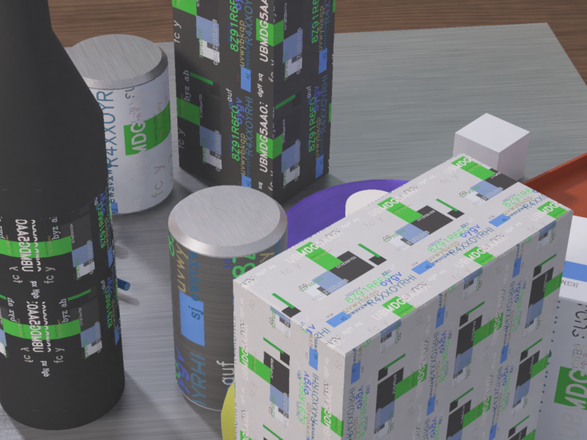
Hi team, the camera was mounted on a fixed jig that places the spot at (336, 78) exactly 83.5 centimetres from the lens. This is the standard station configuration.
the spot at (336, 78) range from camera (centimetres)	83.5
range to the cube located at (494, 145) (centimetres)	71.7
